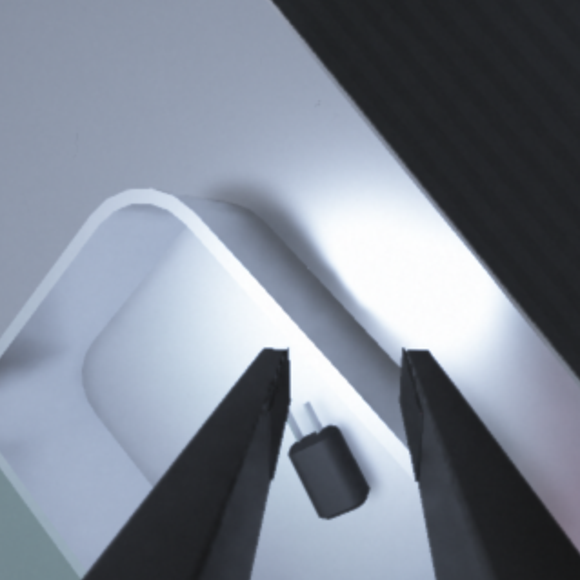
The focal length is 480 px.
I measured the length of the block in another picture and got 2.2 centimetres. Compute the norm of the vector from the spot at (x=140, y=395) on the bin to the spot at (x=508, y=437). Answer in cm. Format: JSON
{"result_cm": 21.7}
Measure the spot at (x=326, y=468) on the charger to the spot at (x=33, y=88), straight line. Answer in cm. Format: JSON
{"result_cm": 29.8}
